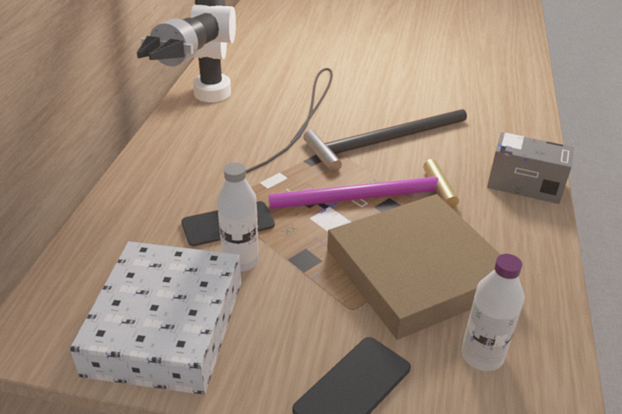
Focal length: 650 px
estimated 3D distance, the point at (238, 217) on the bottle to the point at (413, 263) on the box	26 centimetres.
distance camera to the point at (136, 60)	137.8 centimetres.
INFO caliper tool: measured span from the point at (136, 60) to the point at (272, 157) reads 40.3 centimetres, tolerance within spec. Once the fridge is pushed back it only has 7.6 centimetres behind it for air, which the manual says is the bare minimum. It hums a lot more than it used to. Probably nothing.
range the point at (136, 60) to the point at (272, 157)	40.3 centimetres.
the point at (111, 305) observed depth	85.3 centimetres.
